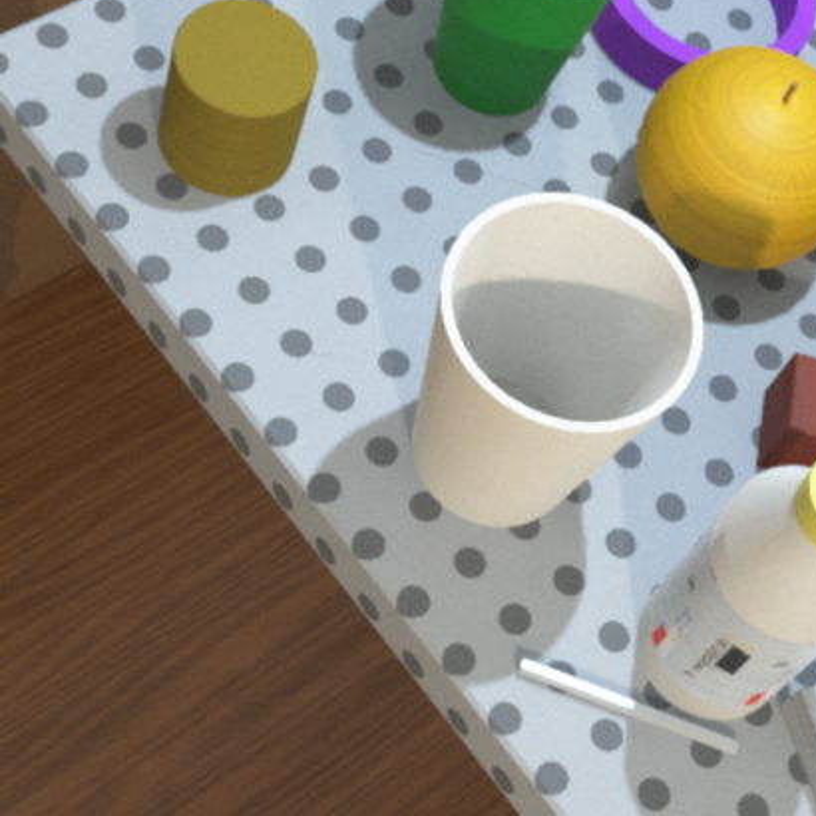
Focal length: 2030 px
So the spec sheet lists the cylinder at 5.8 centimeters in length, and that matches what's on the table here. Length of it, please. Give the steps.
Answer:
Real size ~ 5.8 cm (given)
There's nothing to calculate: the length is 5.8 cm.
